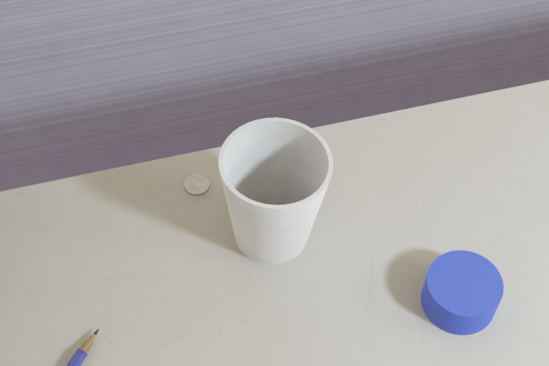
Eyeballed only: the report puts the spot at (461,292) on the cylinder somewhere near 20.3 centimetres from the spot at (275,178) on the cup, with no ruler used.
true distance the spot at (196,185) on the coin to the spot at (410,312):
18.7 centimetres.
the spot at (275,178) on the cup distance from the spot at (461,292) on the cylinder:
15.6 centimetres.
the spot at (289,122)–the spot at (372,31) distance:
58.2 centimetres.
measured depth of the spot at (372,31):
122.8 centimetres.
